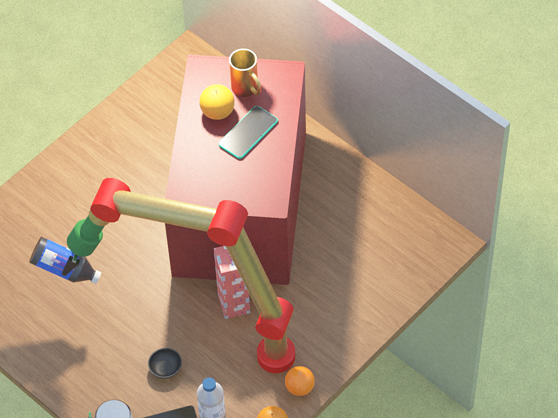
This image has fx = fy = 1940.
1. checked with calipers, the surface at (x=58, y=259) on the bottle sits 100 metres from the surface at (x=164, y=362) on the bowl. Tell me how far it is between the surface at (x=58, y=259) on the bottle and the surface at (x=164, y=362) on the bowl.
That 100 metres doesn't fit this picture. I'd estimate 0.36 metres.
